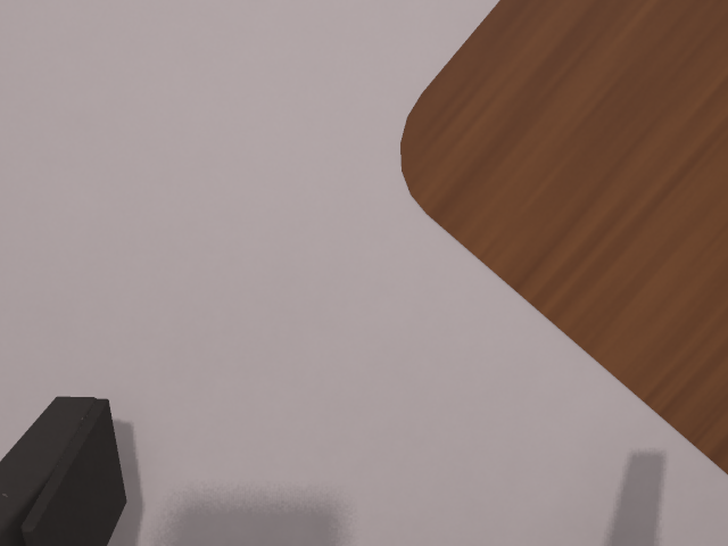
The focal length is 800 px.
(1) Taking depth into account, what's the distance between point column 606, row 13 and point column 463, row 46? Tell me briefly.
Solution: ~29 millimetres
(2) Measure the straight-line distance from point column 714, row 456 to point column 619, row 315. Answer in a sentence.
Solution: The distance is about 48 millimetres.
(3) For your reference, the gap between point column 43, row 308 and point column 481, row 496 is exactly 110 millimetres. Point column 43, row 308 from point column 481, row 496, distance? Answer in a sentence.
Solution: I get 110 millimetres.
